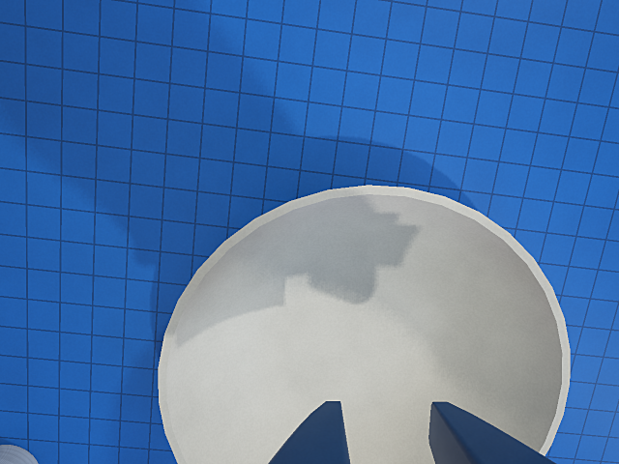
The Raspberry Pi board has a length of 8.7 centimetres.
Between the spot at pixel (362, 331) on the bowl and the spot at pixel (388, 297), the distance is 1.9 centimetres.
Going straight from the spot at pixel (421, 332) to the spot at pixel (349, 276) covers 4.1 centimetres.
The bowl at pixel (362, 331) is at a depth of 18.2 centimetres.
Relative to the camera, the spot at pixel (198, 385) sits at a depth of 16.3 centimetres.
